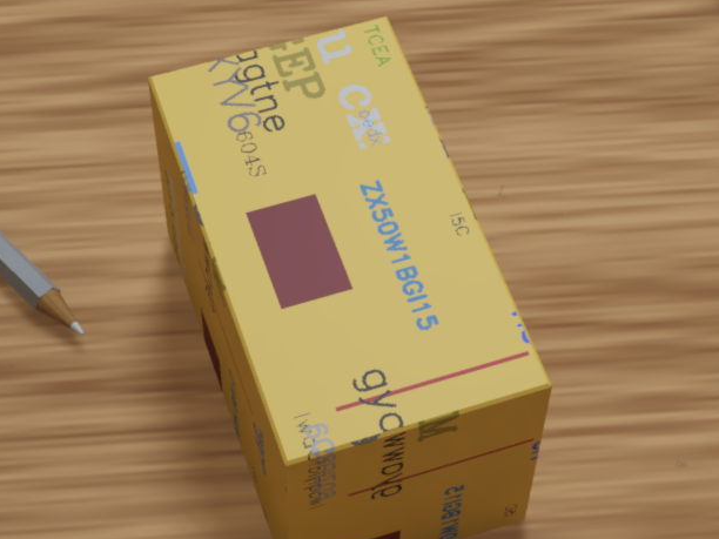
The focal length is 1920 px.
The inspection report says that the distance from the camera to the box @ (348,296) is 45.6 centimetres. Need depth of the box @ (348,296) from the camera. No need to estimate: it's 45.6 centimetres.
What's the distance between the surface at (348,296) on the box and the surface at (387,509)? It comes to 5.5 centimetres.
